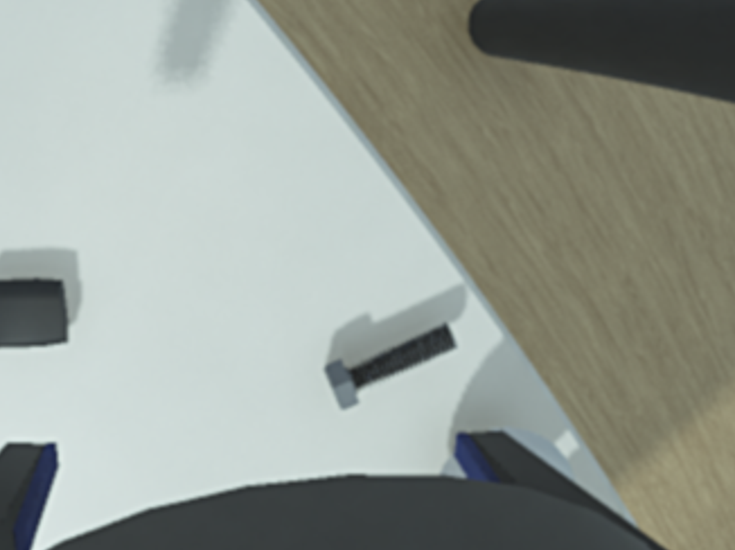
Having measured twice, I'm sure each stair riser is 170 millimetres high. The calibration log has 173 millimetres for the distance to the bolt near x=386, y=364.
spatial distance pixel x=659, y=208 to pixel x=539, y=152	220 millimetres
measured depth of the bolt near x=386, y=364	173 millimetres
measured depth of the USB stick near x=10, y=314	150 millimetres
